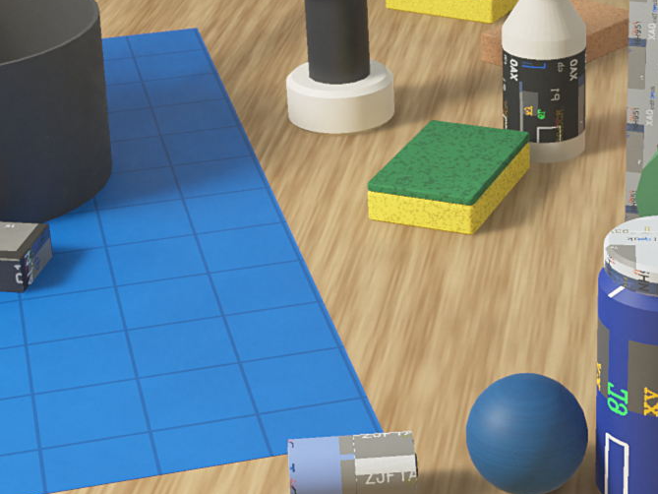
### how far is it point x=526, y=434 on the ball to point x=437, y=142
About 39.9 centimeters, straight-line.

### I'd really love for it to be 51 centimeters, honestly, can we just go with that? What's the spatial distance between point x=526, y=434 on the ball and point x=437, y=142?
It comes to 39.9 centimeters.

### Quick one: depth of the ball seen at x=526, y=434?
84.8 centimeters from the camera.

